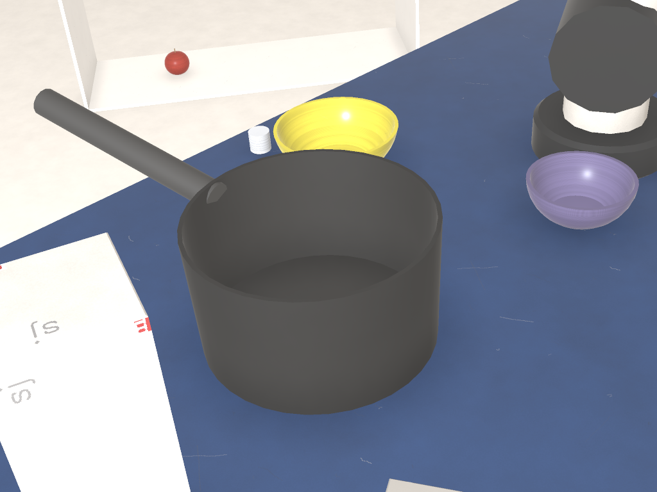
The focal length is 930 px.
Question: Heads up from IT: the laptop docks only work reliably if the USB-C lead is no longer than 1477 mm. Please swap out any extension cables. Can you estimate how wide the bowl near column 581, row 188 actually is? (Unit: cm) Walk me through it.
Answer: Distance from the camera ≈ 70.7 cm
Opposite edges: (527, 190), (637, 190)
Apparent size = 637 − 527 = 110 px
Actual size = distance from the camera × apparent size / focal length = 70.7 × 110 / 930 = 8.4 cm
